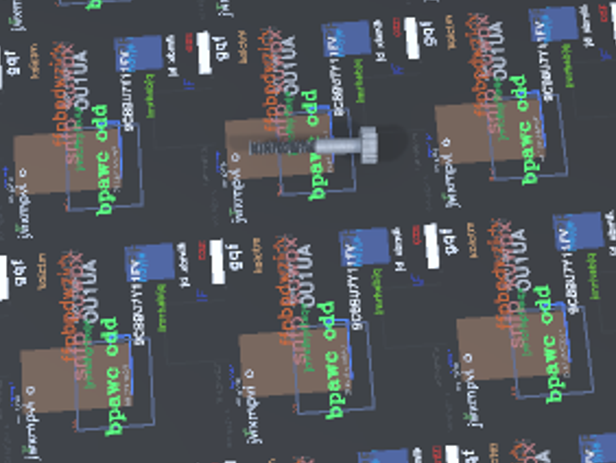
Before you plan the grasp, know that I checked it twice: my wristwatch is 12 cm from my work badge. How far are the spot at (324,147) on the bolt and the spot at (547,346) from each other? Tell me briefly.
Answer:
Somewhere around 7.6 cm.
